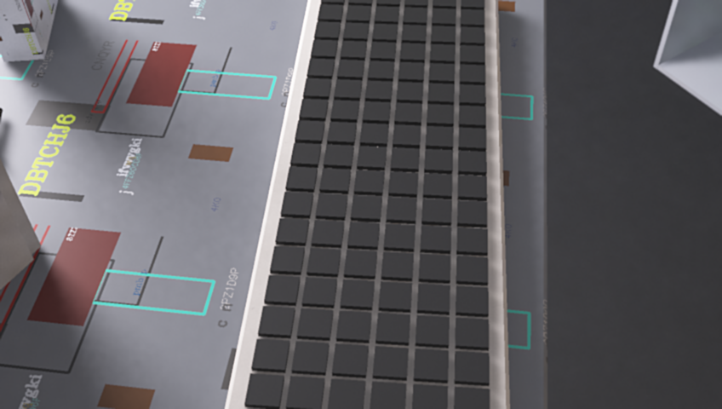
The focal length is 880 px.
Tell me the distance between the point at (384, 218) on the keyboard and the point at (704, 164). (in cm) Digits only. 121.6
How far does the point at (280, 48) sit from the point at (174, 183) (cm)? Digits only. 13.4
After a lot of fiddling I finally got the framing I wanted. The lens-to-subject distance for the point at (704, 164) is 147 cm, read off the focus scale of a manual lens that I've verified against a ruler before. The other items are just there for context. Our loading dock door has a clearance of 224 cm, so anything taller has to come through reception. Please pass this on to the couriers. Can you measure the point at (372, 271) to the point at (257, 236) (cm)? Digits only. 7.2
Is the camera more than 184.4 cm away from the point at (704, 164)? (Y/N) N
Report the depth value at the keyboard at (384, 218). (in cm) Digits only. 45.5
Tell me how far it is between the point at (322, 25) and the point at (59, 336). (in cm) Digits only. 25.1
